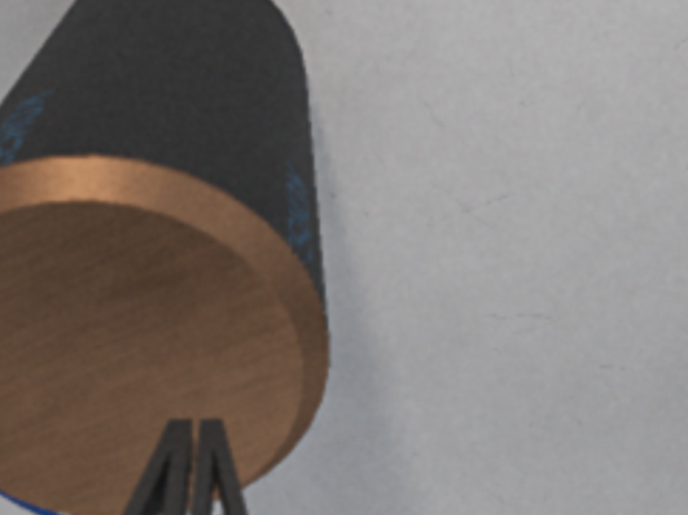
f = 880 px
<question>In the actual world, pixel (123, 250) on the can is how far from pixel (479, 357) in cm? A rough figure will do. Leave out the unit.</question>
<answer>19</answer>
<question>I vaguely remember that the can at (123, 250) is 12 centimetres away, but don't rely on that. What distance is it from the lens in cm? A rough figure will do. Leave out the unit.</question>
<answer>11</answer>
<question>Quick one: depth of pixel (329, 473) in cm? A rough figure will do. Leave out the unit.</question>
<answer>31</answer>
